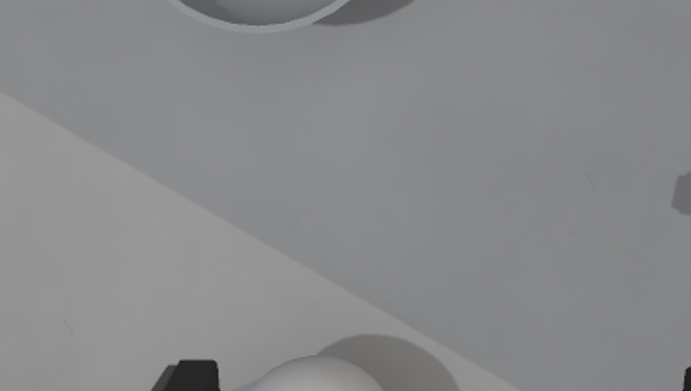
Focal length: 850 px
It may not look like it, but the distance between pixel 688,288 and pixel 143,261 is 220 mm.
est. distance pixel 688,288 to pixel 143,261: 220 mm
